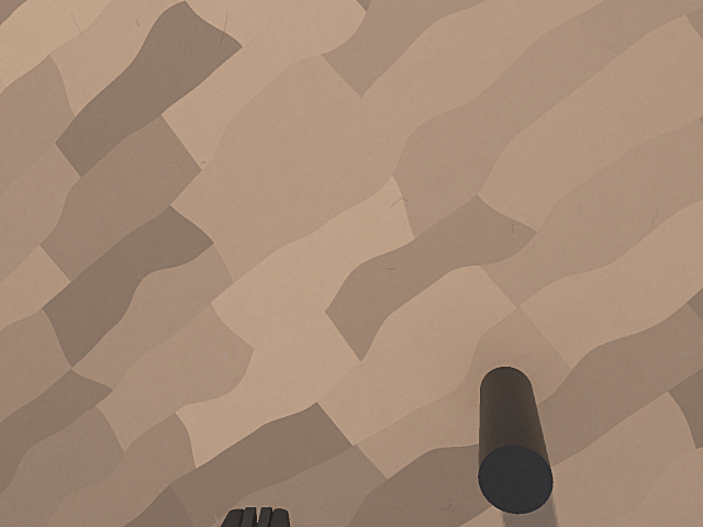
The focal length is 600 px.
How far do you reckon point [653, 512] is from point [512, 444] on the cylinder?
approx. 129 mm

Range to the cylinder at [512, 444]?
approx. 201 mm

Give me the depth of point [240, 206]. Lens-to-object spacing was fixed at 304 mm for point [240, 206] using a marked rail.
304 mm

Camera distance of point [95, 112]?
approx. 314 mm

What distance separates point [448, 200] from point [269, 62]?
approx. 109 mm

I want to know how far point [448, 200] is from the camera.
approx. 281 mm

